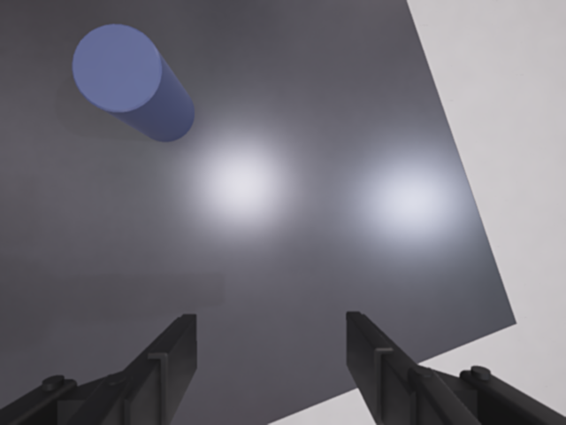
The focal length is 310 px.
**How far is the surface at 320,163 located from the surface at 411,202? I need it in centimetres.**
8.3

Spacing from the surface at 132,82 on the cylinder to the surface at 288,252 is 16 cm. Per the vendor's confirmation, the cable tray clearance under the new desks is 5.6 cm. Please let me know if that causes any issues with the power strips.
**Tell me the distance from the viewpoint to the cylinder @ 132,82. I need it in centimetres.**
16.7

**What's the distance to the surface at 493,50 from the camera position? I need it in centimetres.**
89.6

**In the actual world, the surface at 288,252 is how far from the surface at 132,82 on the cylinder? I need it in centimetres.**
16

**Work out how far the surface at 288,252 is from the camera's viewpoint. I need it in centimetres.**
25.6

